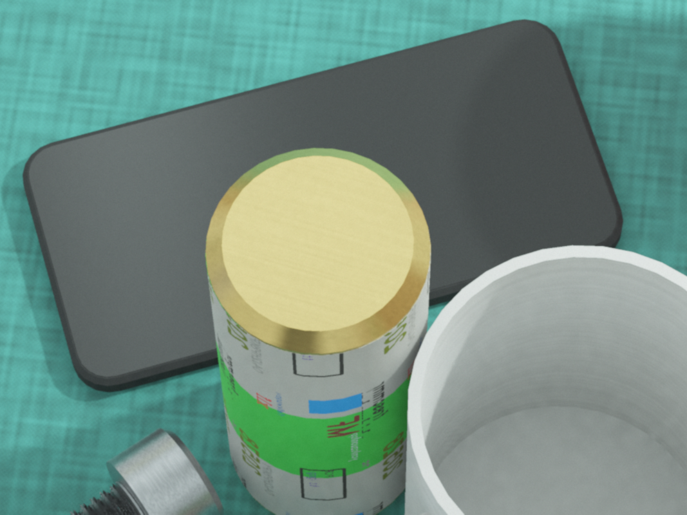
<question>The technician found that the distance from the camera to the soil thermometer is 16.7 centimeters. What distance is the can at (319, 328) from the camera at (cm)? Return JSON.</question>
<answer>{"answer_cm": 68.9}</answer>
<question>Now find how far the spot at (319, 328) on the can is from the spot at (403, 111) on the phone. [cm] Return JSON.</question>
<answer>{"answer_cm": 17.5}</answer>
